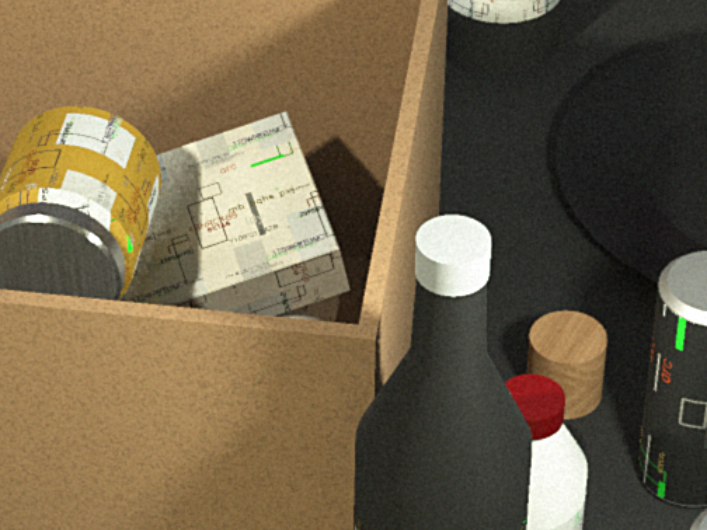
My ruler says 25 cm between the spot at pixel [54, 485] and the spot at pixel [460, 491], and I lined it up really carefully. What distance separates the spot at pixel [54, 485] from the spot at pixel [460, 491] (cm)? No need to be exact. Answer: 25
